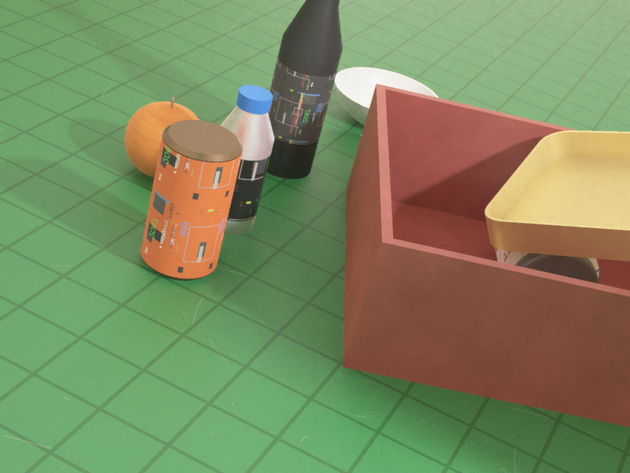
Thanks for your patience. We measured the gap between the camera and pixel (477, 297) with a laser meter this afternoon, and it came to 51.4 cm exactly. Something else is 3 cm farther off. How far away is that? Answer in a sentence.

It works out to 54.4 cm.

